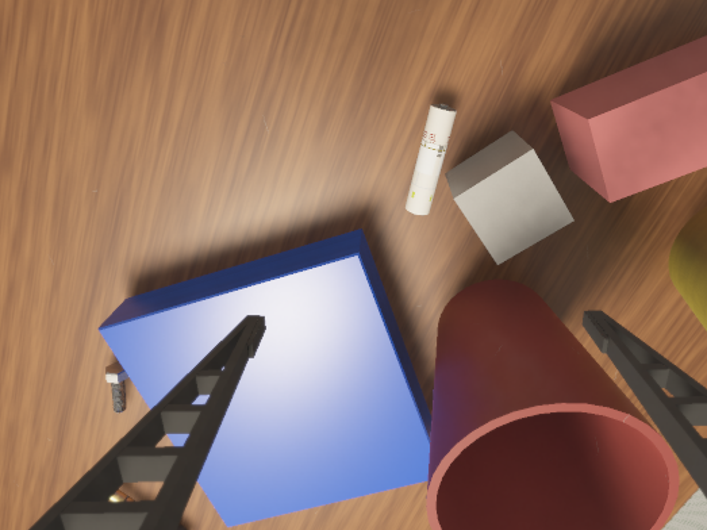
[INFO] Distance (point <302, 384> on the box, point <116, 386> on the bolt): 0.098 m.
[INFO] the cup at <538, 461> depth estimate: 0.206 m.
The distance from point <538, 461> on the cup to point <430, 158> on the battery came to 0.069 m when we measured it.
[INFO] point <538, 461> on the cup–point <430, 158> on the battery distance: 0.069 m.
